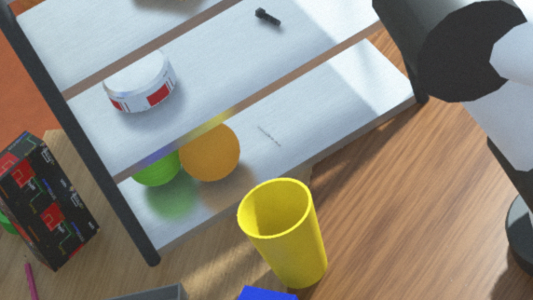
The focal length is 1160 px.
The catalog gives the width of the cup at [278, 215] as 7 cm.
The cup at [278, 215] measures 7 cm across.
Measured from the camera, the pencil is 132 cm away.
